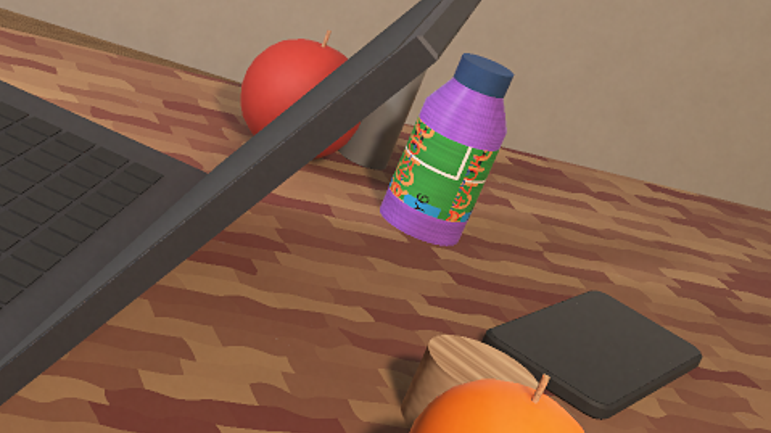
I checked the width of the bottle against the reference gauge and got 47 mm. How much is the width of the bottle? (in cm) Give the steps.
Physical size = 4.7 cm (as stated)
No estimate is needed, so the answer is 4.7 cm.
